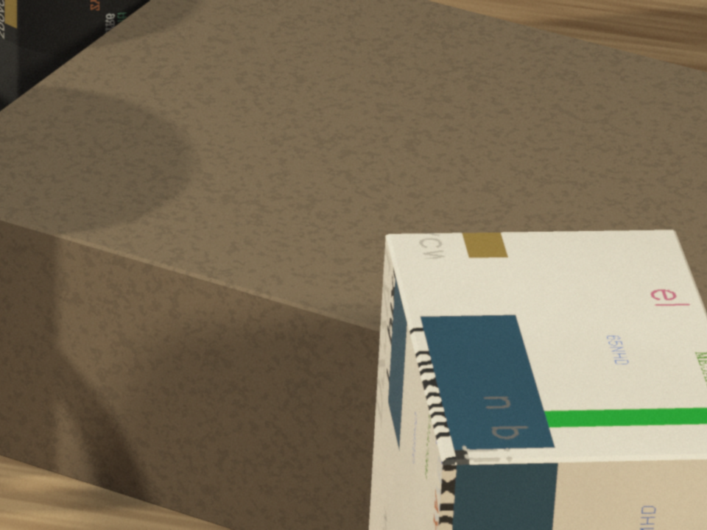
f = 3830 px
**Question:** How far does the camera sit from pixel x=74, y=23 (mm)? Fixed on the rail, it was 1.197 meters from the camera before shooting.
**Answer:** 1197 mm

